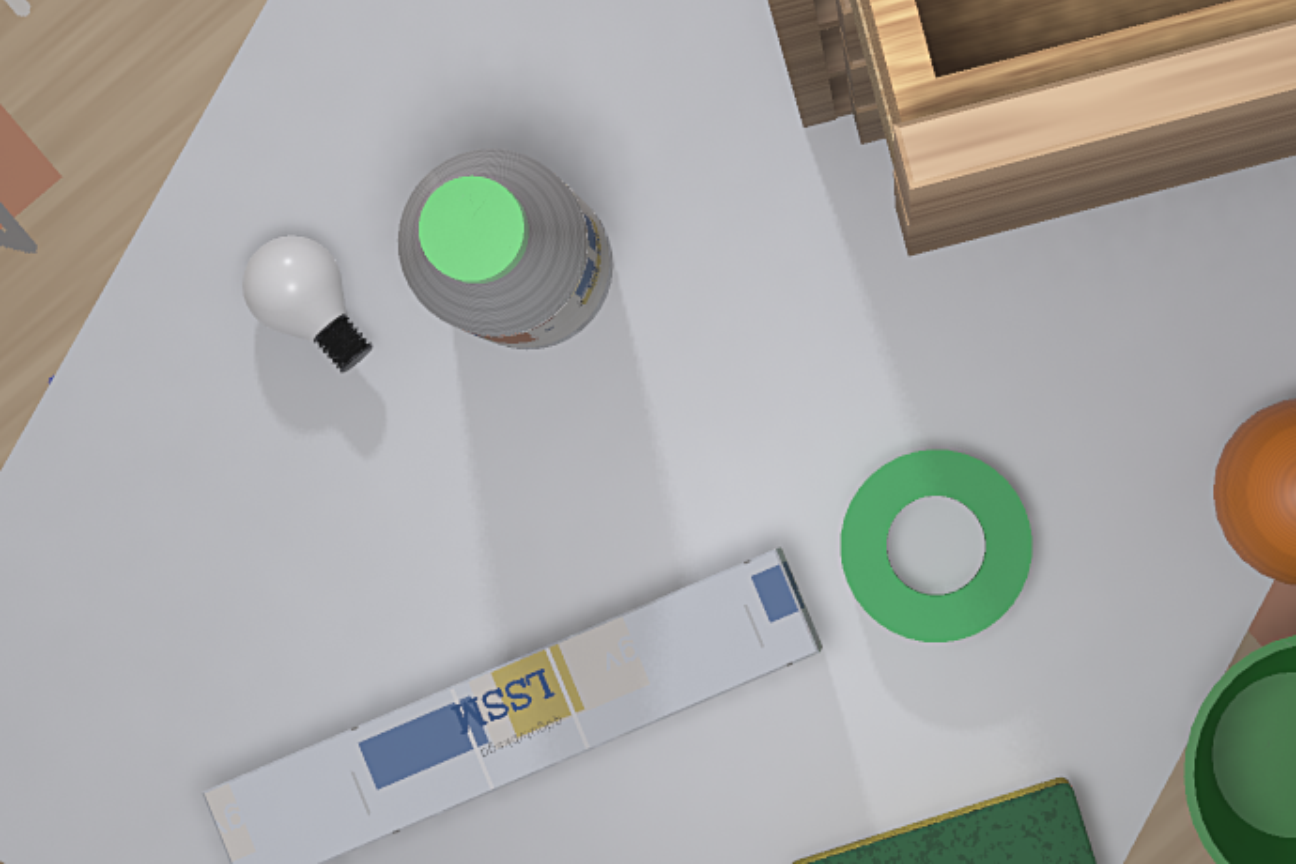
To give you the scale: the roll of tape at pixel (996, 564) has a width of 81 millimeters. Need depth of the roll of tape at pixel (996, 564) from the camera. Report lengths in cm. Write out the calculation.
Actual size ≈ 8.1 cm (from the question)
Edges: (868, 478), (1004, 613)
Size in pixels = √((1004 − 868)² + (613 − 478)²) = 192 px
Focal length ≈ 3530 px
Distance from the camera = focal length × actual size ÷ size in pixels = 3530 × 8.1 ÷ 192 = 148.9 cm
